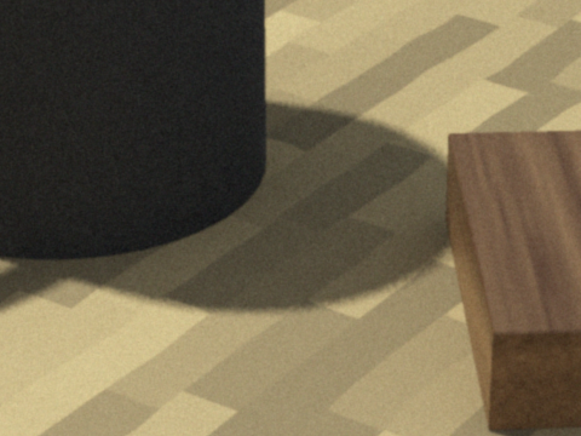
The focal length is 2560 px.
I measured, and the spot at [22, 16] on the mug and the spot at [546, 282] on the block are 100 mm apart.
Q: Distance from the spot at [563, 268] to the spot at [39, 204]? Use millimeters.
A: It comes to 96 mm.
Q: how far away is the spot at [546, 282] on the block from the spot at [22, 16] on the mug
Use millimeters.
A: I get 100 mm.
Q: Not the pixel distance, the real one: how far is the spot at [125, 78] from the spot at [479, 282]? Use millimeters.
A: It comes to 74 mm.
